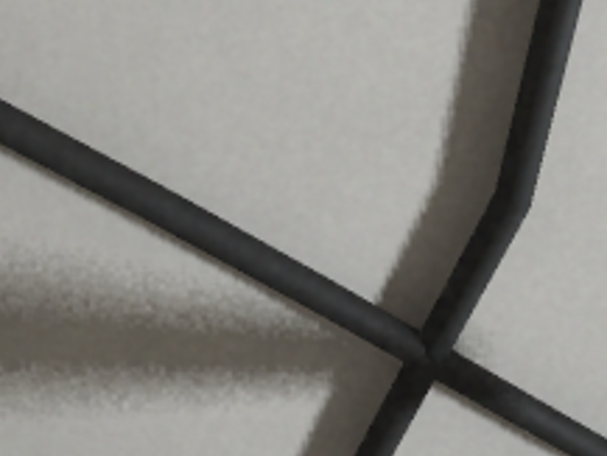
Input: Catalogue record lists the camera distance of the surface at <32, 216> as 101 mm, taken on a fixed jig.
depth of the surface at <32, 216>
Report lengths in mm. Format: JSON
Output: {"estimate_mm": 101}
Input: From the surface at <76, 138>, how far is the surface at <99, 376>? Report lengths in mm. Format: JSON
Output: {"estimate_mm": 28}
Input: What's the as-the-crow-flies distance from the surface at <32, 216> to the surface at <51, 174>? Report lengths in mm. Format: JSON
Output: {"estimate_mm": 5}
